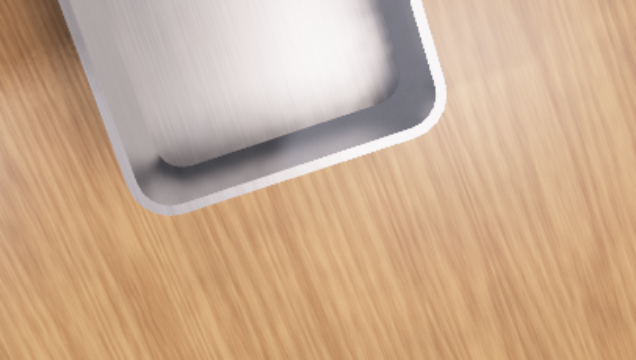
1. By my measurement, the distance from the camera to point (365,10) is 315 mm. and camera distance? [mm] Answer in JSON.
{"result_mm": 315}
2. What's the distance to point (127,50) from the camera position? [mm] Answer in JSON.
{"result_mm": 308}
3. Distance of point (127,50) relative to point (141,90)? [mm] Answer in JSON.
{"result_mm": 18}
